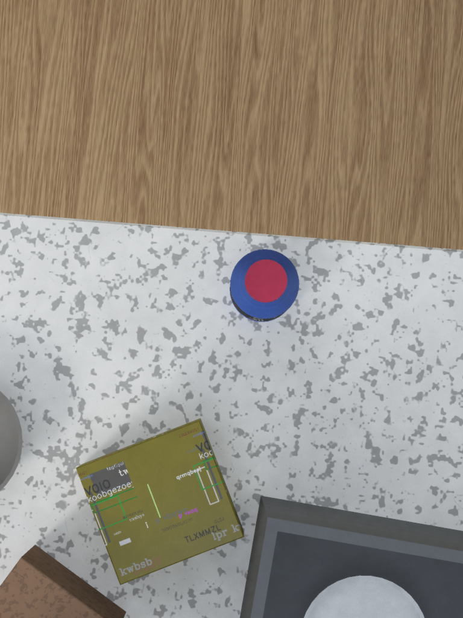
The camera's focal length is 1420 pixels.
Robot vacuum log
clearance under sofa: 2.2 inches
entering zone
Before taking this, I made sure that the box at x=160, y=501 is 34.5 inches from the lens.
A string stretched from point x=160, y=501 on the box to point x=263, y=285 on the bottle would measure 6 inches.
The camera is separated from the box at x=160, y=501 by 34.5 inches.
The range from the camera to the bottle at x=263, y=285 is 32.9 inches.
